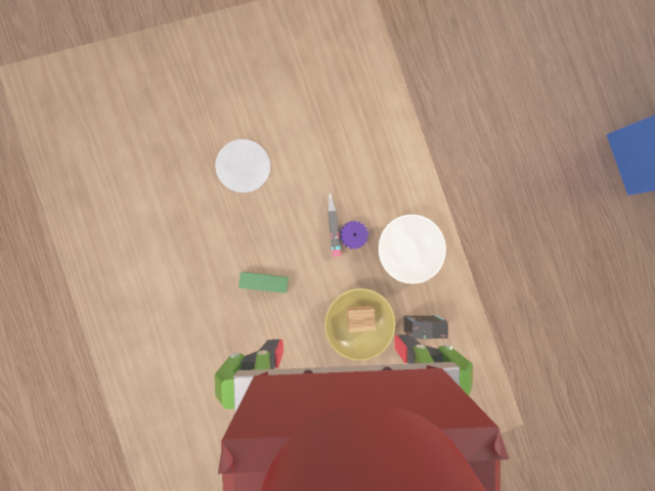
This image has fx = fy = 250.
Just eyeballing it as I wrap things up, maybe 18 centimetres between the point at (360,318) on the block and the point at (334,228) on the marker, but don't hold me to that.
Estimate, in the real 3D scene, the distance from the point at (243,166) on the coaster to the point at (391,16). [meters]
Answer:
1.306m
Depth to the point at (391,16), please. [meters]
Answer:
1.209m
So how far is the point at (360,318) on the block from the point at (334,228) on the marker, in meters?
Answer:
0.161m
